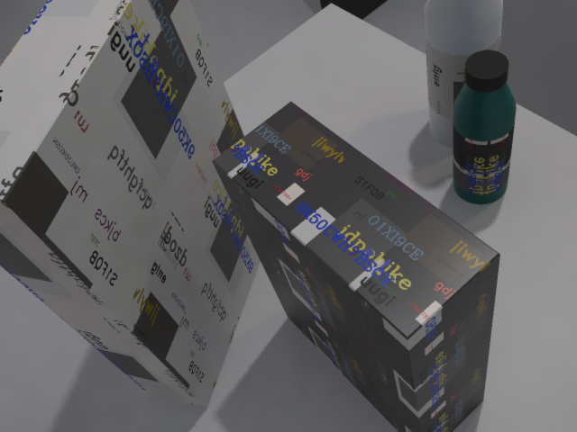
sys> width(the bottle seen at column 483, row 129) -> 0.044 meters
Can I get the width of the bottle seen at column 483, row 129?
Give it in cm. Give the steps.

Actual size = 4.4 cm, as given
So the width is 4.4 cm.
